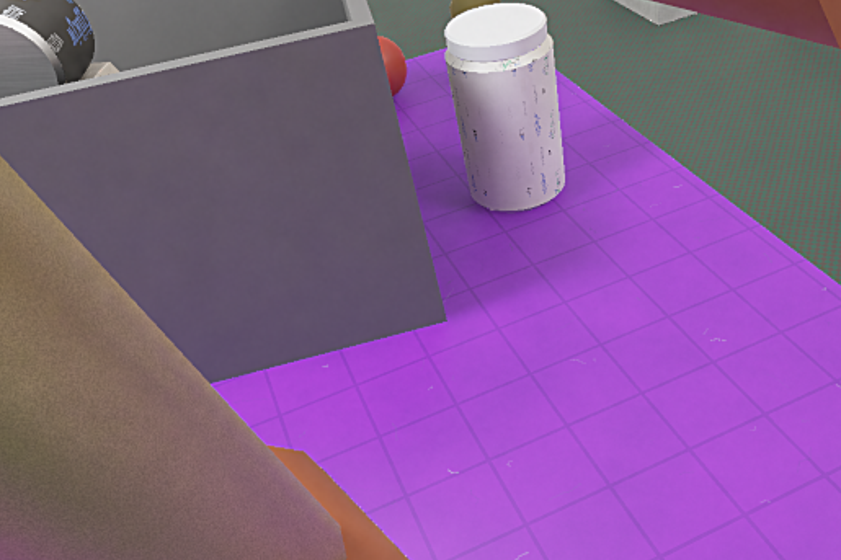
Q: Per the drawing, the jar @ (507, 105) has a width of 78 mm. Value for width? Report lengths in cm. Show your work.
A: Real size ≈ 7.8 cm, as given
So the width is 7.8 cm.
